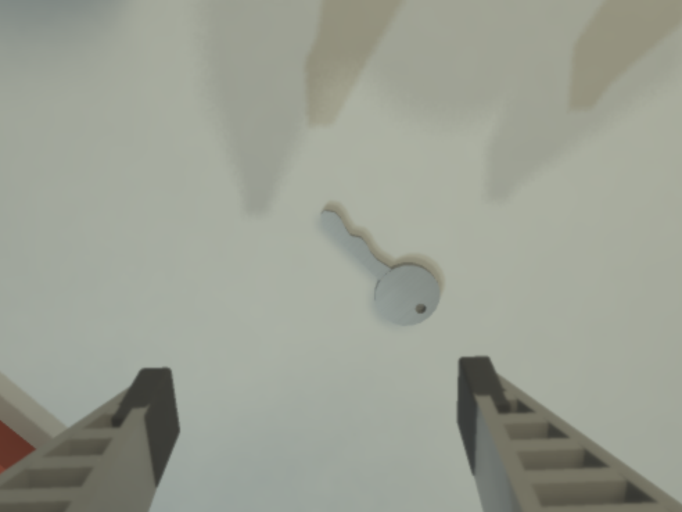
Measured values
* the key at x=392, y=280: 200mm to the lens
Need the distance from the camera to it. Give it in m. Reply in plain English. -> The range from the camera to the key at x=392, y=280 is 0.2 meters.
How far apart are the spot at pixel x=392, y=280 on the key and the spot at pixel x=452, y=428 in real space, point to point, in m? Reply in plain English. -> The Euclidean distance from the spot at pixel x=392, y=280 on the key to the spot at pixel x=452, y=428 measures 0.064 meters.
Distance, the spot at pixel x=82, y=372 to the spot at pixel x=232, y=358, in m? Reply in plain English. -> Measured point to point, the spot at pixel x=82, y=372 and the spot at pixel x=232, y=358 are 0.052 meters apart.
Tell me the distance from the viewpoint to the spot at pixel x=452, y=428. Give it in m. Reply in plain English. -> The camera is separated from the spot at pixel x=452, y=428 by 0.223 meters.
